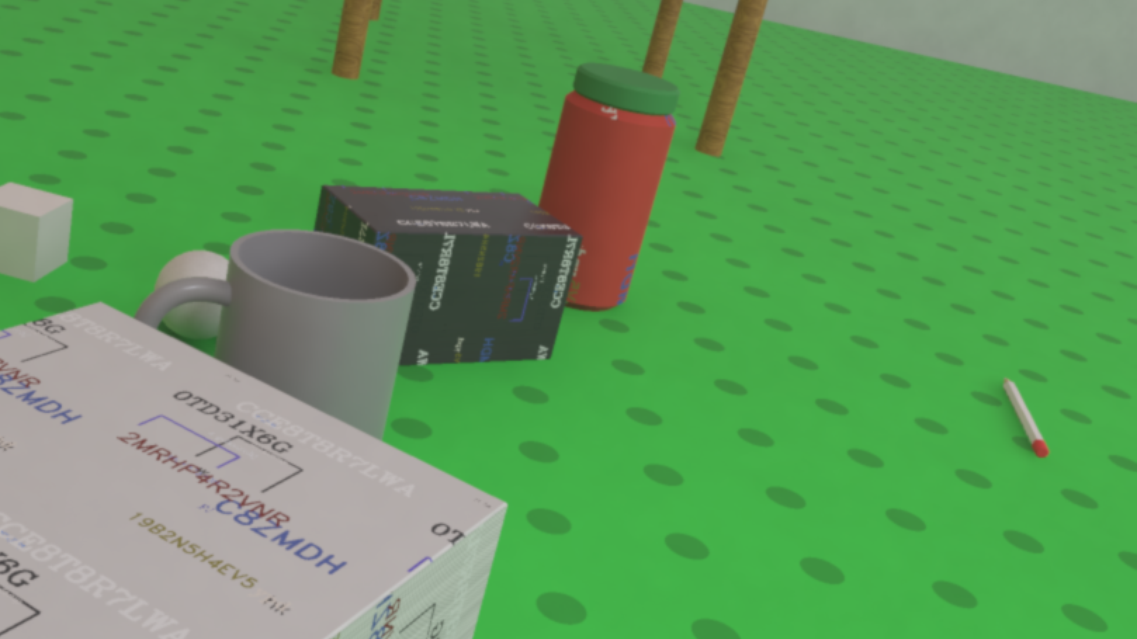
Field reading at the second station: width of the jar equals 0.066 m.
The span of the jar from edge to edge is 0.066 m.
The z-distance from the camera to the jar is 0.704 m.
